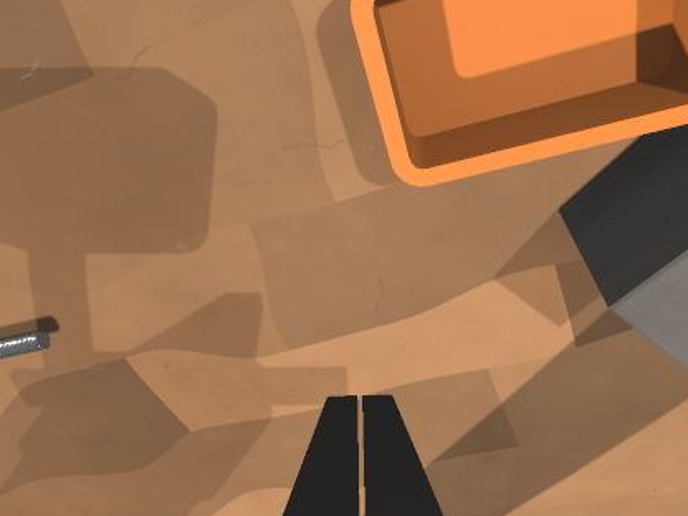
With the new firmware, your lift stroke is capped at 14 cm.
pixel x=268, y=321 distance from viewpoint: 23 cm
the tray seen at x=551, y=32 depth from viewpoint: 16 cm
